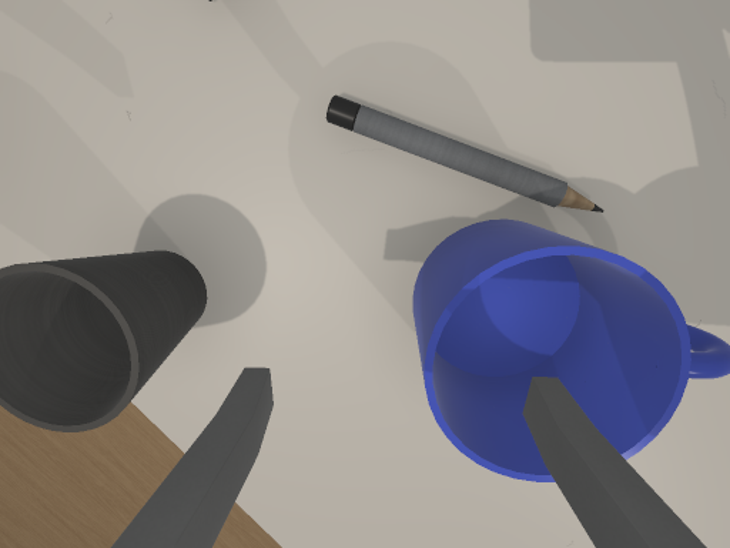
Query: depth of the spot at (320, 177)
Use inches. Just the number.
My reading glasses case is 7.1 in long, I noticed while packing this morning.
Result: 8.1
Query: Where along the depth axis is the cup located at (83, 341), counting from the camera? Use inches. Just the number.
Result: 7.7
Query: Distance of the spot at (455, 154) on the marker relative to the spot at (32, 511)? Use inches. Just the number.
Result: 56.6
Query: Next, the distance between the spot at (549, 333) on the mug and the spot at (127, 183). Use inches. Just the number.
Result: 9.4
